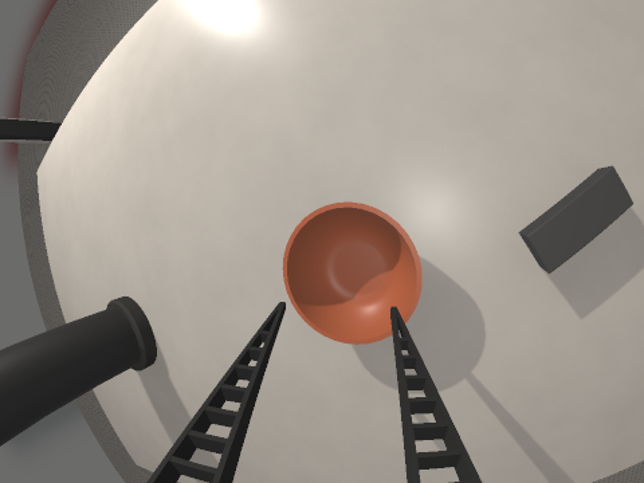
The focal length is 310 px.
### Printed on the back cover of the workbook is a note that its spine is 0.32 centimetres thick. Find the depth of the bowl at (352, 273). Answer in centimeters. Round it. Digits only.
20

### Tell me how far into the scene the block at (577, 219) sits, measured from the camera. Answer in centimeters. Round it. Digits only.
13

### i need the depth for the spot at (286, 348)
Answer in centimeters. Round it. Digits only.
24

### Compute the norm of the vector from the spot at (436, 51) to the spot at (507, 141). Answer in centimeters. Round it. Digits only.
7

